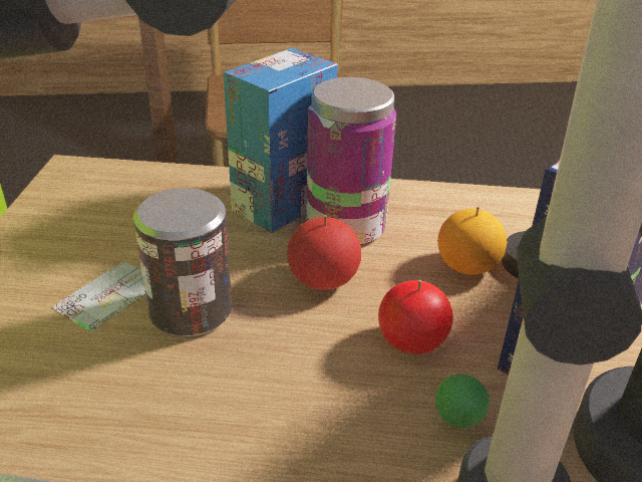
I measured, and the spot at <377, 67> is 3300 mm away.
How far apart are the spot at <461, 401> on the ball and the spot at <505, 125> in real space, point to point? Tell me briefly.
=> Straight line: 2706 mm.
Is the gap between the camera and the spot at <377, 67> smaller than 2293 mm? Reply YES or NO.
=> NO
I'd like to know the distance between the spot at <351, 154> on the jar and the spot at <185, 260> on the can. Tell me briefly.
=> Straight line: 194 mm.
